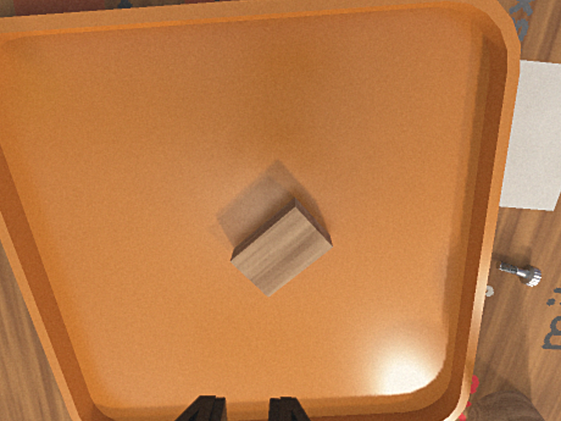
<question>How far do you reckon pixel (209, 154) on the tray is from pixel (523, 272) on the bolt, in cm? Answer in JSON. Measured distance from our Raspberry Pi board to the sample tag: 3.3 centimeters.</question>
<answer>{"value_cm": 15.3}</answer>
